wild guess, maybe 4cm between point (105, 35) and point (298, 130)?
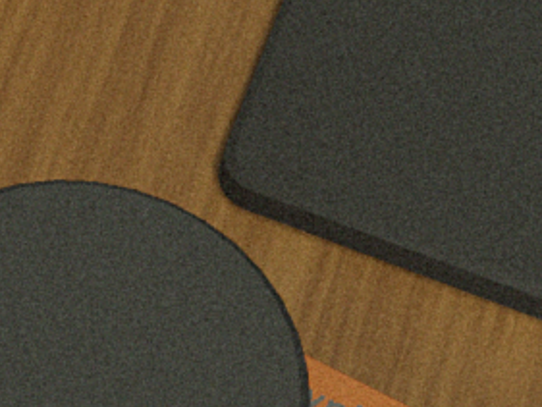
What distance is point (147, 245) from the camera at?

That's 56.9cm.

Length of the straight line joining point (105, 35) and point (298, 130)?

Straight line: 5.2cm.

